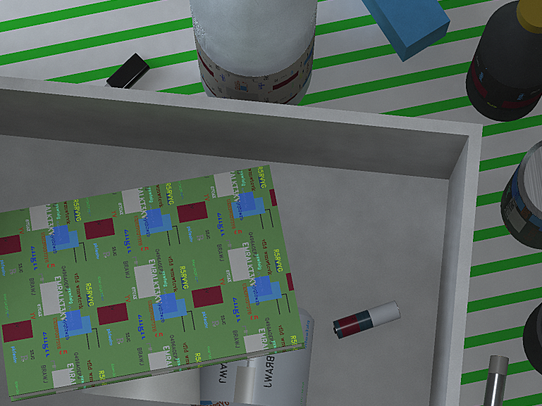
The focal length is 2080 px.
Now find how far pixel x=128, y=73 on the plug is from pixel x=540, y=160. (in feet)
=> 1.1
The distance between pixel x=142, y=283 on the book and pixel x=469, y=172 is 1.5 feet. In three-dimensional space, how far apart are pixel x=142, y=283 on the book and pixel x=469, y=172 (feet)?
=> 1.5
